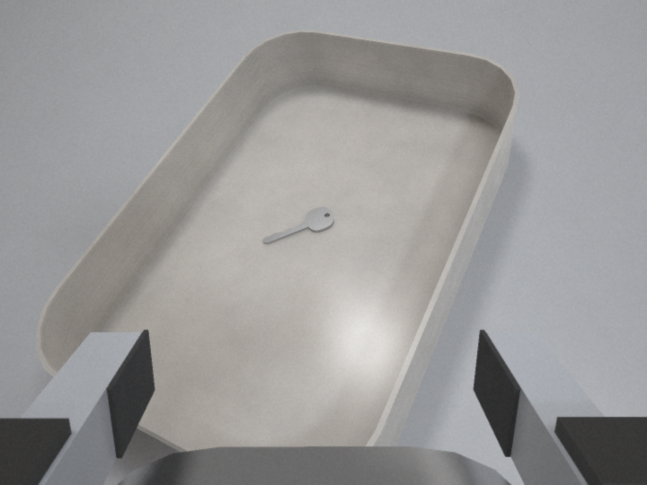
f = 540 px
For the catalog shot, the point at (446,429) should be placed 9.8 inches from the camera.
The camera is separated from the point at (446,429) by 11.7 inches.
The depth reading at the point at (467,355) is 12.6 inches.
